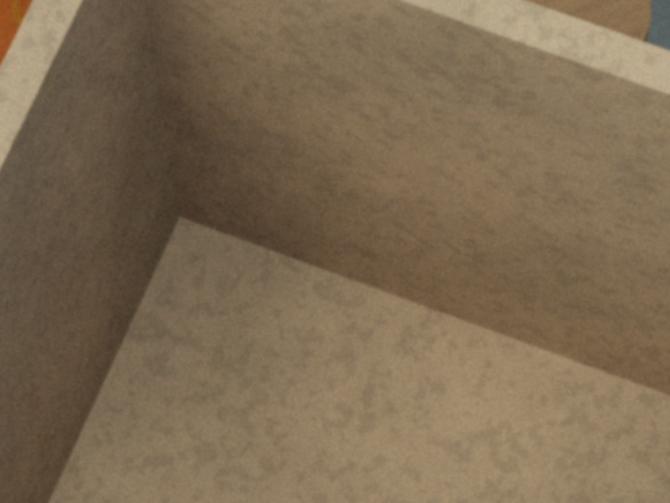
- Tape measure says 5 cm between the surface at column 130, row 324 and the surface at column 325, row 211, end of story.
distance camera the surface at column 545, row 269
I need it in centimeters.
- about 56.3 cm
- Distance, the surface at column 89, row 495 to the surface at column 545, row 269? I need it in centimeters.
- about 10 cm
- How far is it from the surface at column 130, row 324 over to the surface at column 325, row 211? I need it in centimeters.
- 5 cm
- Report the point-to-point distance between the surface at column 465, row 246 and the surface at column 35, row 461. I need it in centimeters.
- about 8.9 cm
